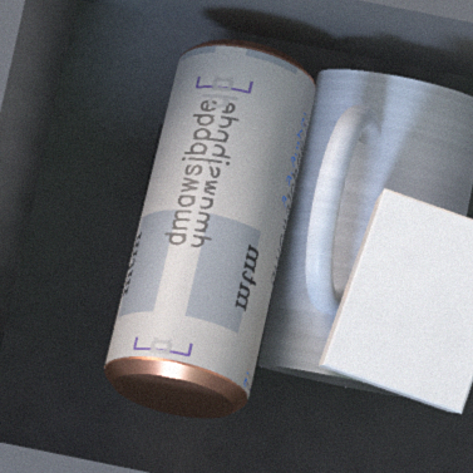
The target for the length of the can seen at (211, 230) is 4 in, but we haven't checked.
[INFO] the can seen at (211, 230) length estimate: 6 in
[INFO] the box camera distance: 37 in
